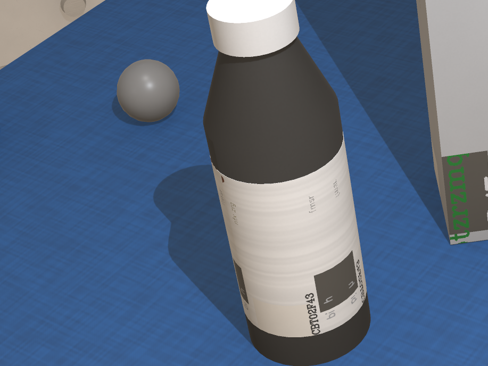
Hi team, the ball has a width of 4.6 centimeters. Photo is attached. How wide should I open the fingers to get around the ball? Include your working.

True size = 4.6 cm, as given
Answer: 4.6 cm
